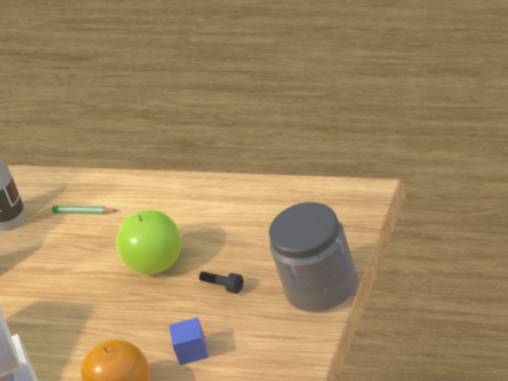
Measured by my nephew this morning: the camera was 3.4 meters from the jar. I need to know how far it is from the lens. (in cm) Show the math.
Depth = 340.0 cm (your figure)
So the depth is 340.0 cm.
